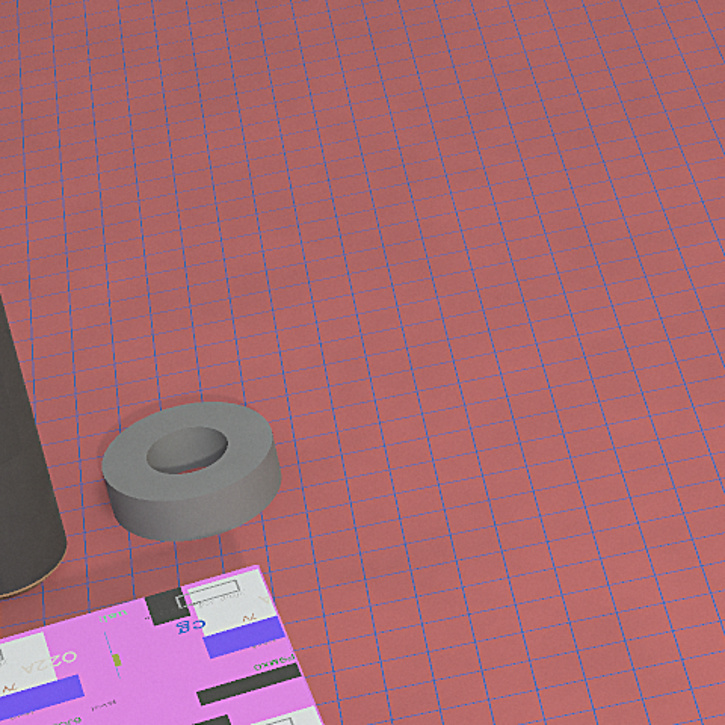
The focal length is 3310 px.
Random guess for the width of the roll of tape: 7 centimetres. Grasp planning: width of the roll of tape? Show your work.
Depth ~ 126.5 cm
Edge pixels: (109, 492), (274, 451)
Apparent size = sqrt((274 - 109)**2 + (492 - 451)**2) = 170 px
Actual size = depth * apparent size / focal length = 126.5 * 170 / 3310 = 6.5 cm
